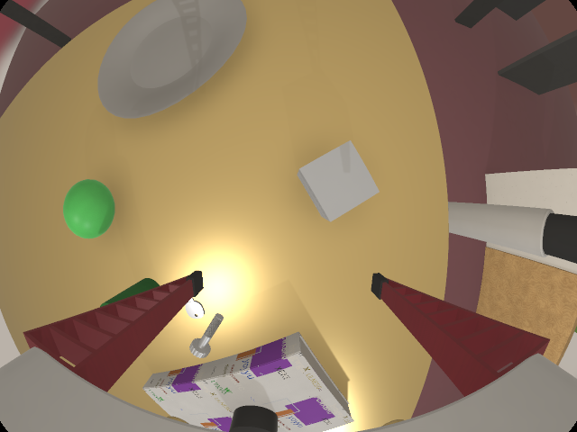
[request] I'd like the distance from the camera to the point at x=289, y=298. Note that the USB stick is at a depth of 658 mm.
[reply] Around 217 mm
